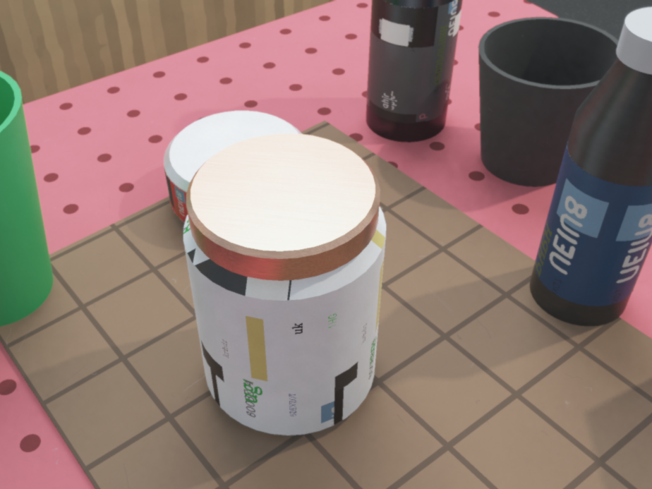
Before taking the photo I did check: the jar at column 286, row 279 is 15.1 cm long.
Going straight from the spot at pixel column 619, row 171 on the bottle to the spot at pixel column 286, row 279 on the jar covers 17.6 cm.
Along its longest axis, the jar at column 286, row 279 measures 15.1 cm.
